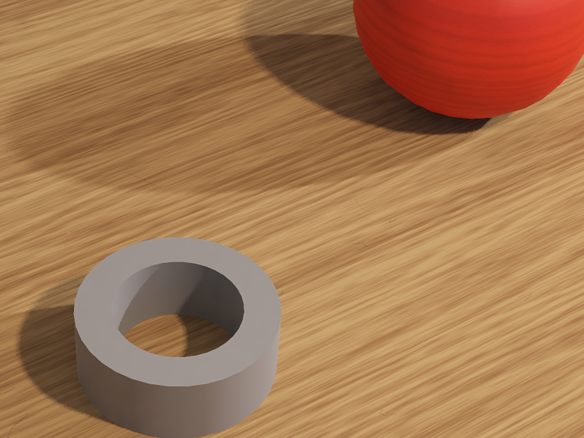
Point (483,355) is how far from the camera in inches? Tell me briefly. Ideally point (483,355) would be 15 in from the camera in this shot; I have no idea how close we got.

Estimated at 14.2 in.

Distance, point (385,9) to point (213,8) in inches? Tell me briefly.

It's about 3.4 in.

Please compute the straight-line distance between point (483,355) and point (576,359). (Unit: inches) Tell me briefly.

About 0.9 in apart.

